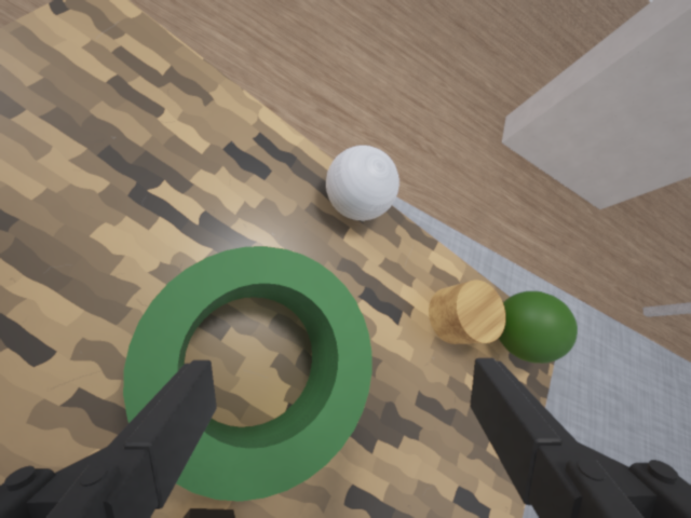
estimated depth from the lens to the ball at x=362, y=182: 8.2 in.
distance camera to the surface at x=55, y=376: 6.4 in.
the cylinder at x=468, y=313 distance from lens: 9.1 in.
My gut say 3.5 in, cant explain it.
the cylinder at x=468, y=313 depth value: 9.1 in.
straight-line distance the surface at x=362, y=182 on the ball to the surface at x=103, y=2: 8.6 in.
